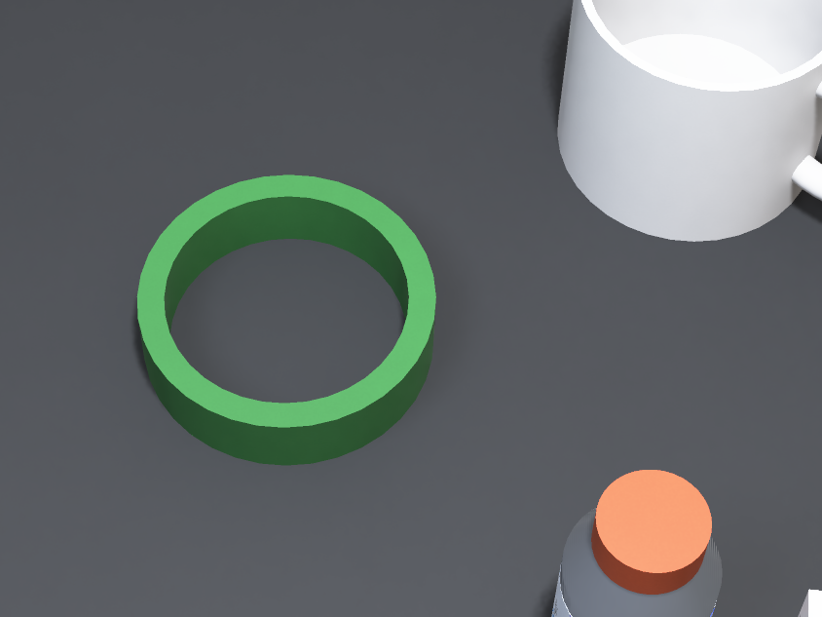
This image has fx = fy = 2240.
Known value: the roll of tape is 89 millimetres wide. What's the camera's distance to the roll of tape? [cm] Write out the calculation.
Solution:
Physical size = 8.9 cm (given)
Edges: (140, 332), (434, 307)
Size in the image = √((434 − 140)² + (332 − 307)²) = 295 px
Distance from the camera = focal length × physical size ÷ size in the image = 2240 × 8.9 ÷ 295 = 67.6 cm
